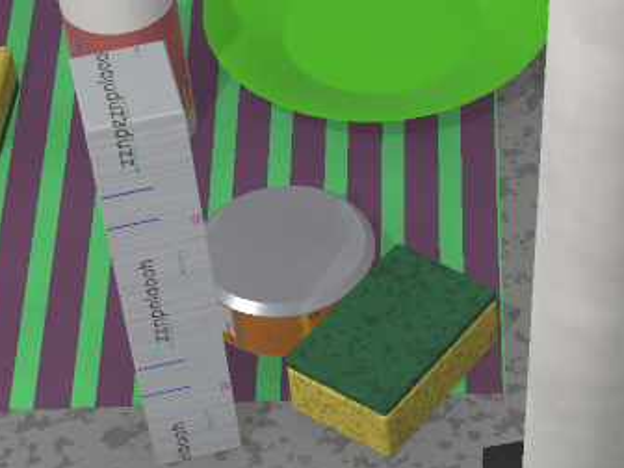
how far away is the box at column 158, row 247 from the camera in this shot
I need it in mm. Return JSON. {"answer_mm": 994}
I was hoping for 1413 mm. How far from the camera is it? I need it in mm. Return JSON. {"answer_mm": 994}
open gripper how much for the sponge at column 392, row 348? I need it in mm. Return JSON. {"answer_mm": 63}
